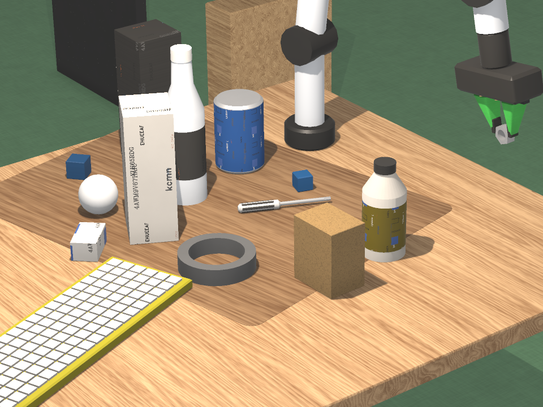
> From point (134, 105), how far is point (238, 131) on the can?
About 0.26 metres.
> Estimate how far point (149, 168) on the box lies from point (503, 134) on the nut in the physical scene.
It's about 0.51 metres.
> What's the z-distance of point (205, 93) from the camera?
4.66 metres, roughly.
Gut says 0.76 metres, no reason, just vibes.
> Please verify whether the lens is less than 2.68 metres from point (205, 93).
no
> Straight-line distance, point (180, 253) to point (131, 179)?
roughly 0.12 metres
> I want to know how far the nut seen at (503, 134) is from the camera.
Roughly 2.43 metres.
